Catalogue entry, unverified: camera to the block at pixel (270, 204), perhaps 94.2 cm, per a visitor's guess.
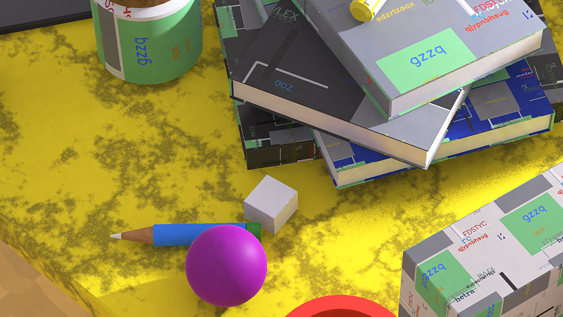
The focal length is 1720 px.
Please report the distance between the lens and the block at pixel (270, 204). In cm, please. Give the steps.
True size ≈ 3.4 cm
Edge pixels: (251, 193), (290, 215)
Size in pixels = sqrt((290 - 251)^2 + (215 - 193)^2) = 45 px
Depth = focal length * true size / size in pixels = 1720 * 3.4 / 45 = 130.0 cm
